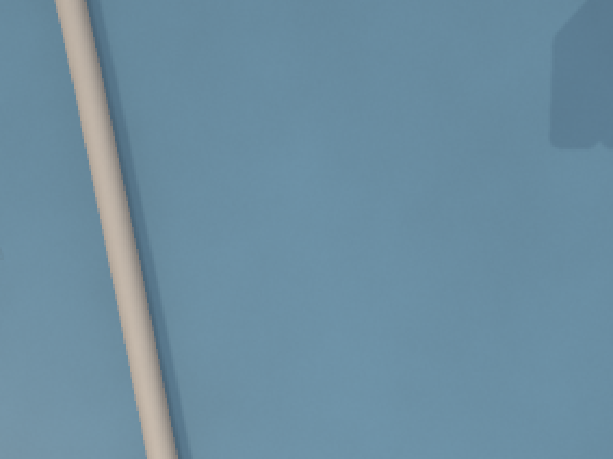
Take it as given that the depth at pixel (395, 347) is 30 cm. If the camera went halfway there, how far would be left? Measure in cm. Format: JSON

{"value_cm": 15}

